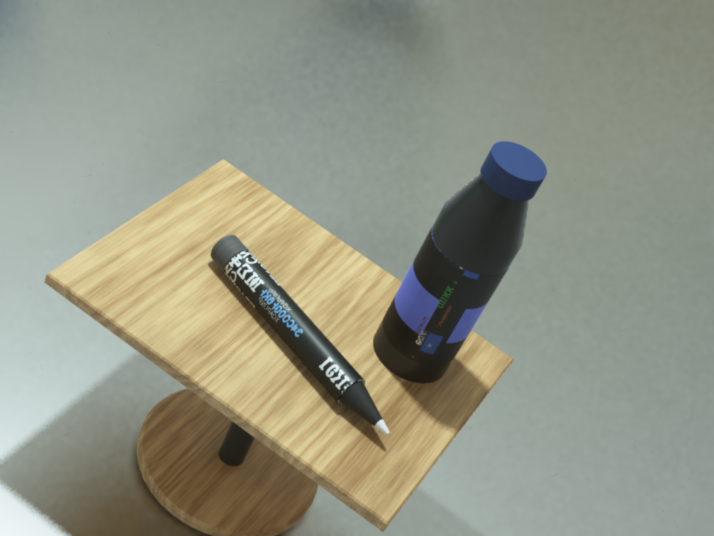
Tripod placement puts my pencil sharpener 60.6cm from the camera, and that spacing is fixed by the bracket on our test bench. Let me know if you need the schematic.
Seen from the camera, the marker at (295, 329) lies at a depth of 64.2cm.
